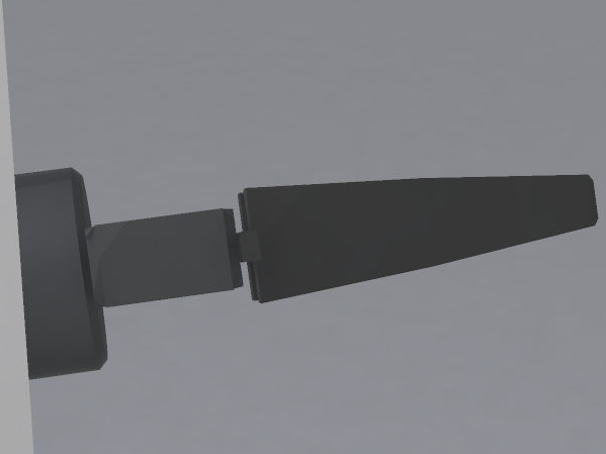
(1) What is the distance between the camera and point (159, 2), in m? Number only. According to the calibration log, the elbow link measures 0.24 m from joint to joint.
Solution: 5.273
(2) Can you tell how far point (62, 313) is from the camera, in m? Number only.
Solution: 0.539
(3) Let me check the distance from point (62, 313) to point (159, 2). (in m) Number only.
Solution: 4.802
